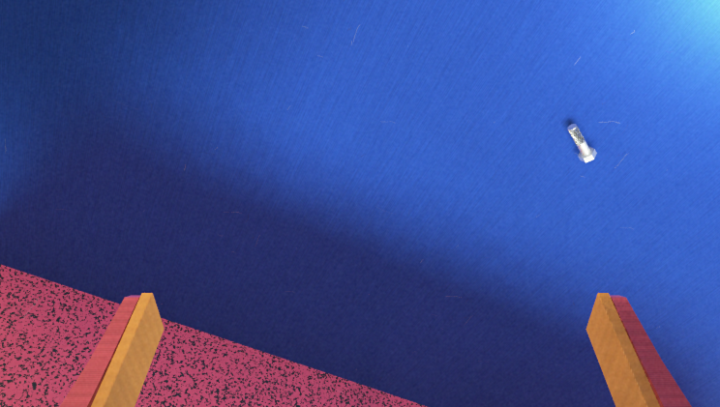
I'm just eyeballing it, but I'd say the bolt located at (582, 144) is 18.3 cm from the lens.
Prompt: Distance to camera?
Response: 35.5 cm.

